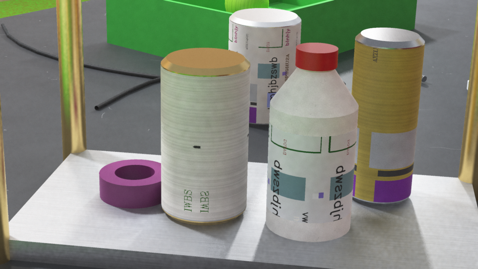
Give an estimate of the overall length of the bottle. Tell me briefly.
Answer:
Estimated 0.144 m.
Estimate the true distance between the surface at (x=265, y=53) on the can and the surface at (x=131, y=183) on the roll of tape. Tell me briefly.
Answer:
Roughly 0.263 m in a straight line.
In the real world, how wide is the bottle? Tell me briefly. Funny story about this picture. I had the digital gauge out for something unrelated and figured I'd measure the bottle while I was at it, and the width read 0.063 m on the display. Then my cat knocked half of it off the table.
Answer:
The stated value is 0.063 m.
